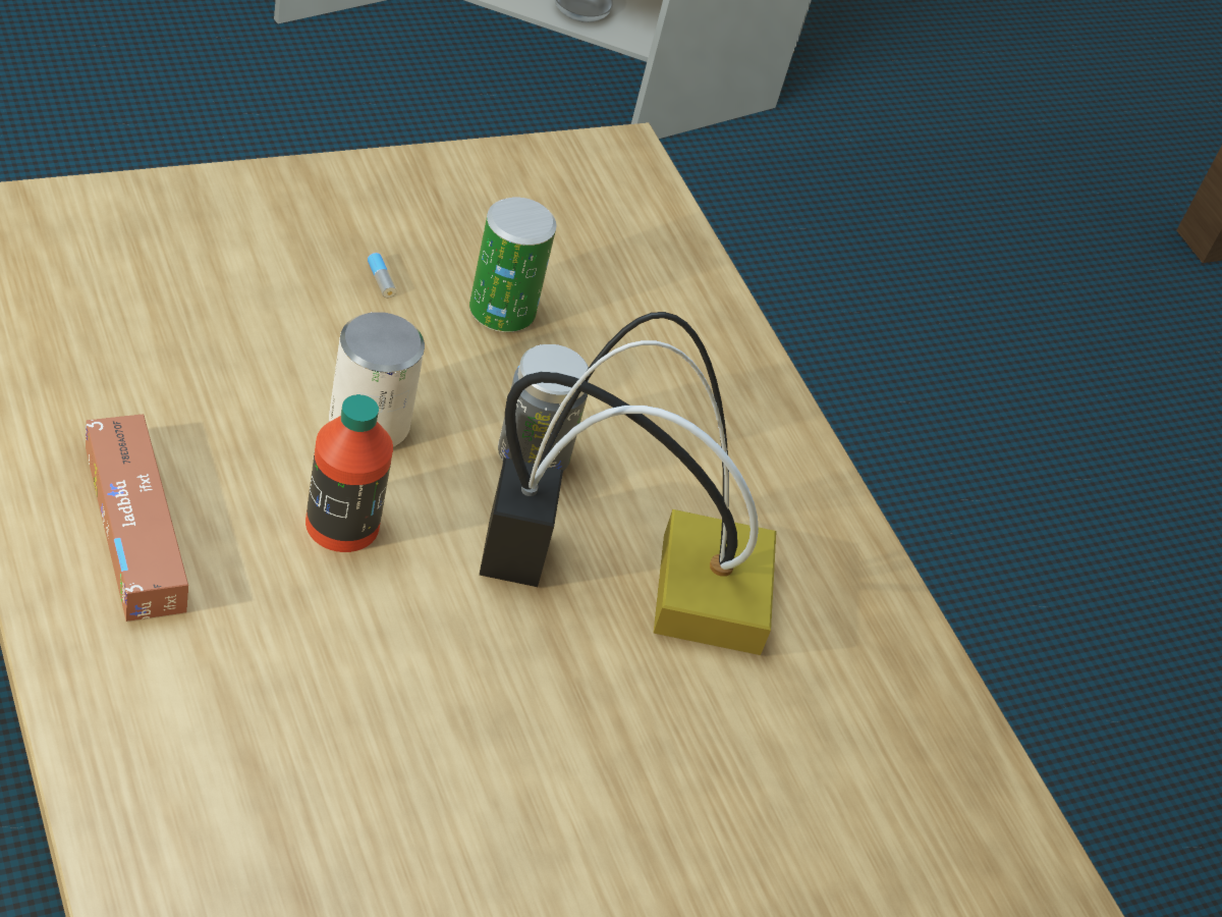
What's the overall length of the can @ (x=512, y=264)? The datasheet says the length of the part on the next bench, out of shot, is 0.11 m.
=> It measures roughly 0.13 m.
